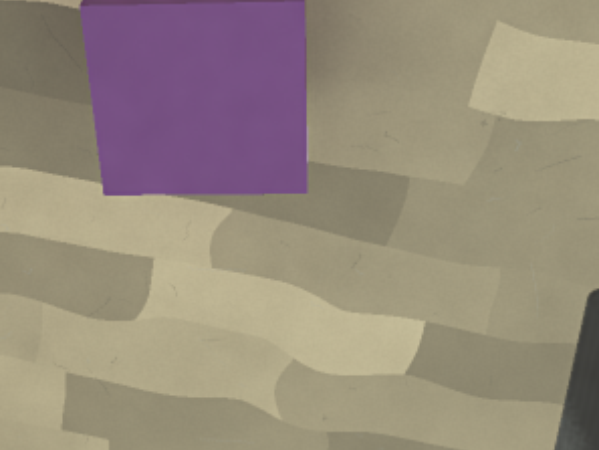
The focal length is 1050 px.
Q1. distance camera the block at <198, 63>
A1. Around 195 millimetres.

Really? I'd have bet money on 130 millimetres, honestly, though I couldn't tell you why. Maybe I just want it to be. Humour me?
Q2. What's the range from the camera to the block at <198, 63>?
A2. Around 195 millimetres.

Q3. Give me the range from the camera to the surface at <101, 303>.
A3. Around 280 millimetres.

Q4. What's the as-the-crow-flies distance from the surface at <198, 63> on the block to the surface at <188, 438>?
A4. Around 146 millimetres.

